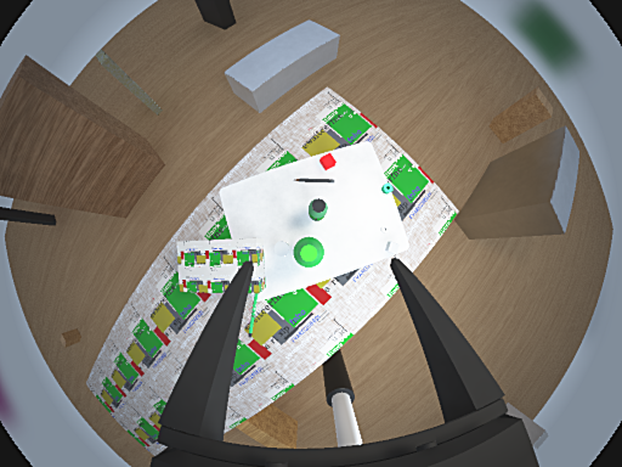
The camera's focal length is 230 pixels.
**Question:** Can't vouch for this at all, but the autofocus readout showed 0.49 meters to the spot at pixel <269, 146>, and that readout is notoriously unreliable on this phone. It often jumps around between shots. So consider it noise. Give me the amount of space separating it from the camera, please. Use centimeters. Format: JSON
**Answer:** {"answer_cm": 62.3}

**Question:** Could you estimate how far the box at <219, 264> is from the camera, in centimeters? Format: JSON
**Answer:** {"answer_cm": 52}

